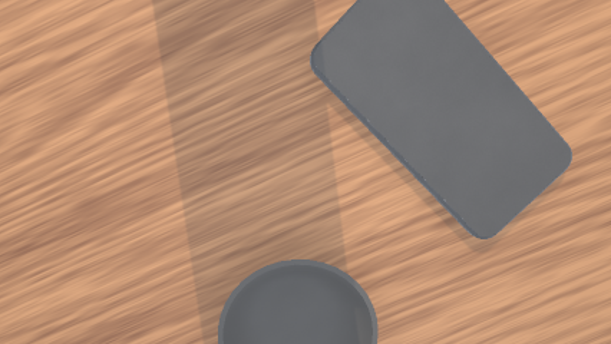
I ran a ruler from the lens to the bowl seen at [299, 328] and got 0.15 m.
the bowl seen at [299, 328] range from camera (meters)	0.15
